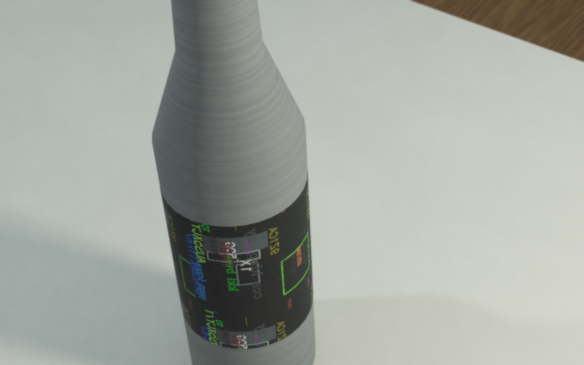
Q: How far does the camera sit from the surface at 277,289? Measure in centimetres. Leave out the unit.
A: 41.8
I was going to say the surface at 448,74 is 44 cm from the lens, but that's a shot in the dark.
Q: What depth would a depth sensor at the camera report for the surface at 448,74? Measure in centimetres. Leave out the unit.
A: 64.3
